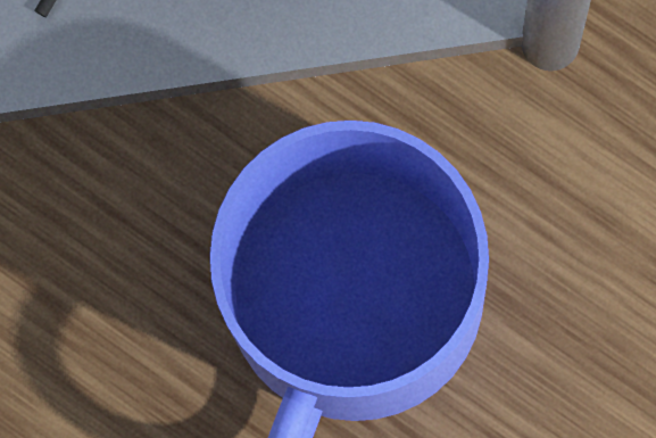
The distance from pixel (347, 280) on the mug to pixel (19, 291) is 0.11 m.
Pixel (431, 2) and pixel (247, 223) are 0.1 m apart.
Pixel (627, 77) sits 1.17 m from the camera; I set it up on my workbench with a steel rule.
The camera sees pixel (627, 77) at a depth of 1.17 m.
